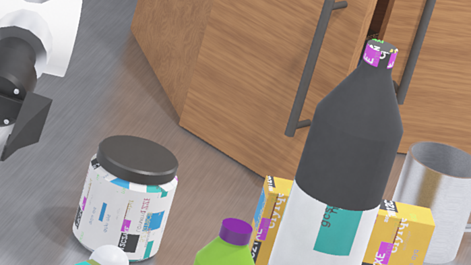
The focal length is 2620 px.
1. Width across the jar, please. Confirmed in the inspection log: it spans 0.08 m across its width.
0.08 m
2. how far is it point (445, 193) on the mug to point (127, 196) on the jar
0.35 m
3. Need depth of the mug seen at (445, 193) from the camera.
2.57 m
